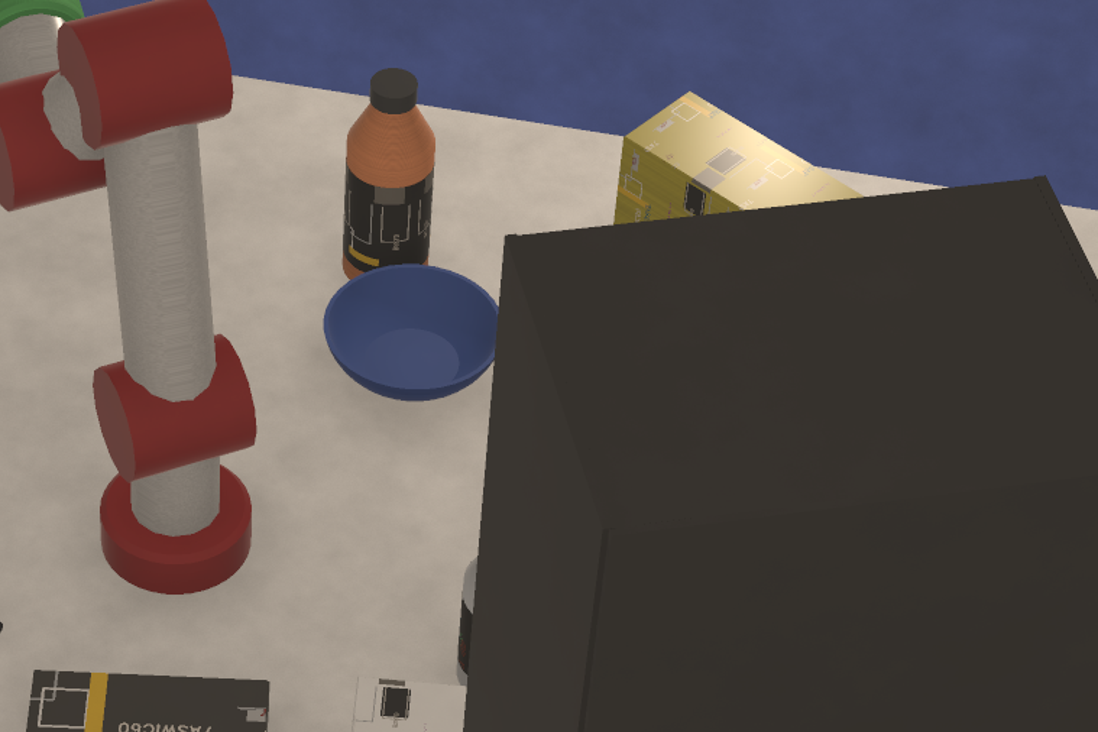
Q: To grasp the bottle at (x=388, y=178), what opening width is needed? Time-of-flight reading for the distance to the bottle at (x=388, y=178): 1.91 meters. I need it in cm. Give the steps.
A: Depth = 191.0 cm, as given
Edge pixels: (346, 173), (433, 176)
Size in the image = √((433 − 346)² + (176 − 173)²) = 87 px
Focal length ≈ 3350 px
Real size = depth × size in the image / focal length = 191.0 × 87 / 3350 = 5.0 cm
